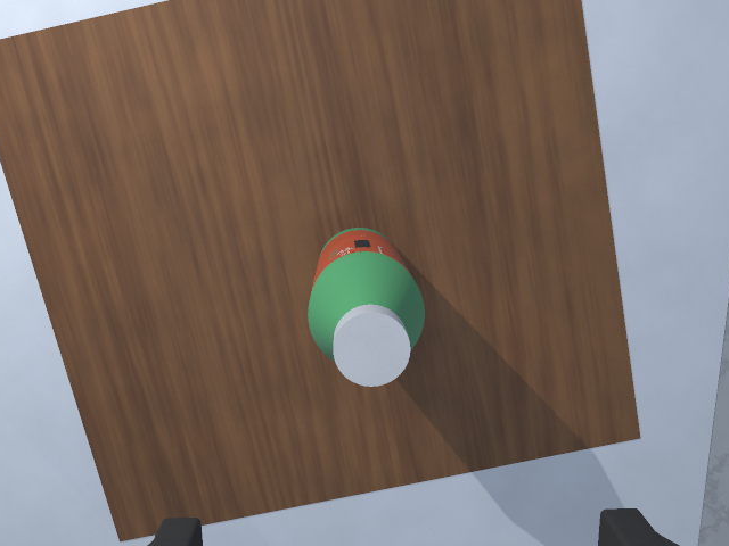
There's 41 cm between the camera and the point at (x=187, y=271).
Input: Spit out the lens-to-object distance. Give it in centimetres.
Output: 41
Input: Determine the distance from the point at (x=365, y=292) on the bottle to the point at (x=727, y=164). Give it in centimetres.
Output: 29
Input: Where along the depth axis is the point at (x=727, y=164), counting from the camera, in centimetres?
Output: 41.1
